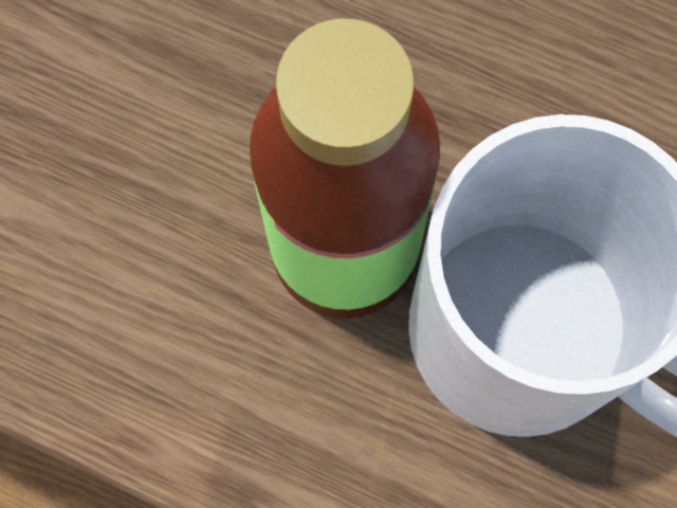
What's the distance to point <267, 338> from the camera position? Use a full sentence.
Point <267, 338> sits 40.9 centimeters from the camera.
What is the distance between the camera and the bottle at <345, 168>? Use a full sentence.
The depth of the bottle at <345, 168> is 29.1 centimeters.
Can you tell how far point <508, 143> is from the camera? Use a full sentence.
The range from the camera to point <508, 143> is 32.5 centimeters.
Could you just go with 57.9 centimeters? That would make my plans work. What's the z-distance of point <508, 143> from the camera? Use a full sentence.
Along the camera's viewing axis, point <508, 143> is 32.5 centimeters out.
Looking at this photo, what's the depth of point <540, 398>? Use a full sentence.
The distance from the camera to point <540, 398> is 32 centimeters.
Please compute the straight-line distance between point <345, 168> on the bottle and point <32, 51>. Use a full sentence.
As the crow flies, point <345, 168> on the bottle to point <32, 51> is 18.5 centimeters.
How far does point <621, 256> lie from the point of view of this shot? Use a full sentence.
The depth of point <621, 256> is 38.7 centimeters.
